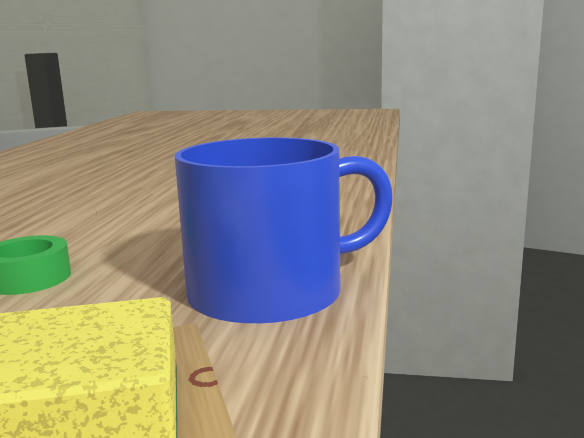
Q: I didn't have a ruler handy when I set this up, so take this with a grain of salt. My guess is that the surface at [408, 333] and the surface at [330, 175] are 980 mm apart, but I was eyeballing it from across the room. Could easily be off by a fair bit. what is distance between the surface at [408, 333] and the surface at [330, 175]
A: 1735 mm
